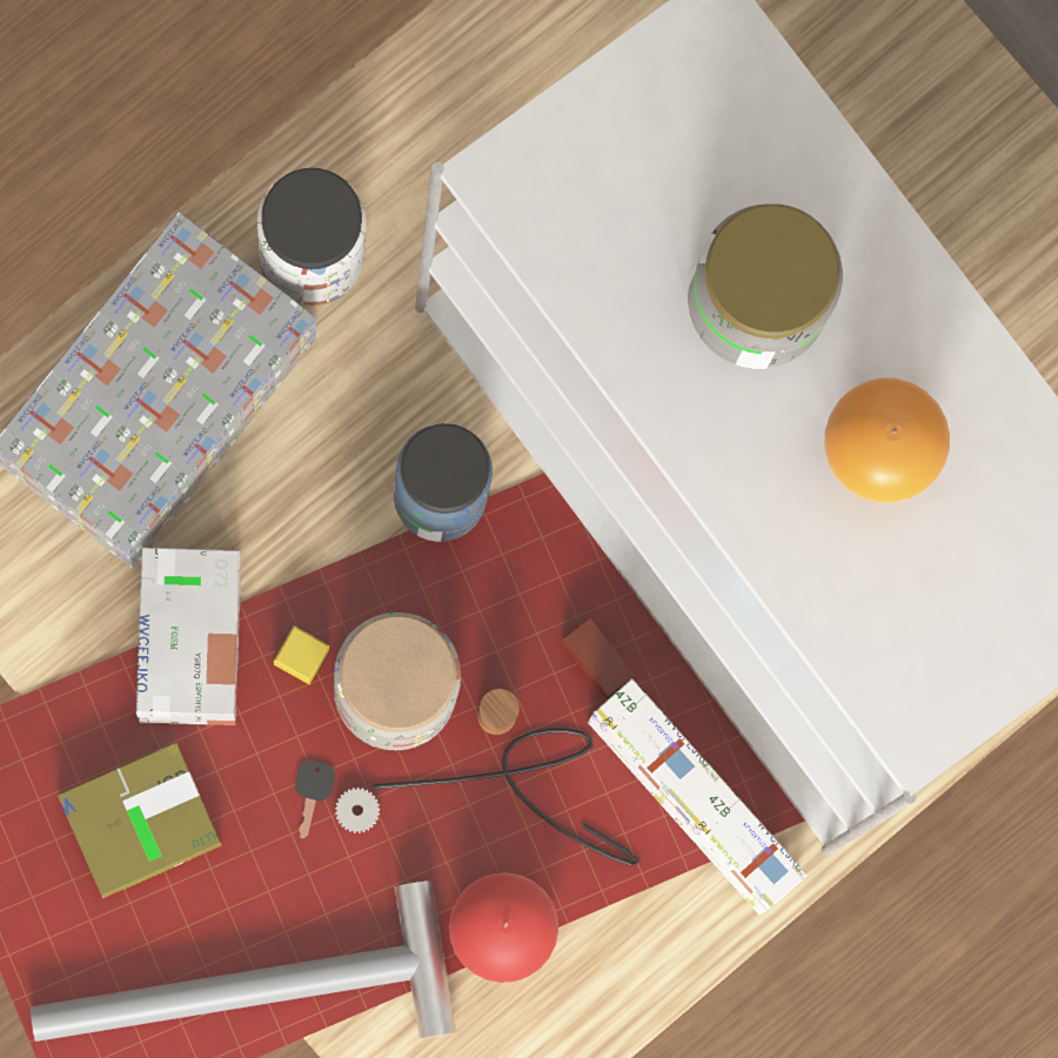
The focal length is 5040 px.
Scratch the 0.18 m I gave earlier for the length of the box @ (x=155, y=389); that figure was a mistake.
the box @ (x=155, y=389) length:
0.22 m
